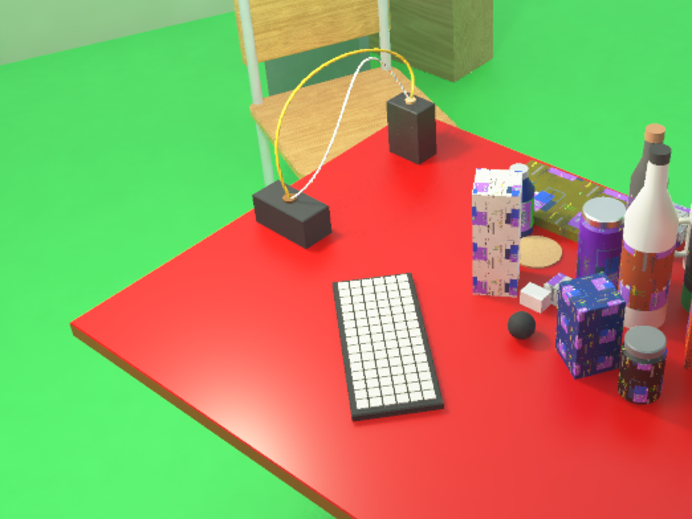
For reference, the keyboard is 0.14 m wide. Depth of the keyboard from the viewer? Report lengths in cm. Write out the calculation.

Physical size = 14.0 cm, as given
Opposite edges: (343, 352), (427, 339)
Size in pixels = √((427 - 343)² + (352 - 339)²) = 85 px
Focal length ≈ 1070 px
Distance = focal length · physical size / size in pixels = 1070 · 14.0 / 85 = 176.2 cm
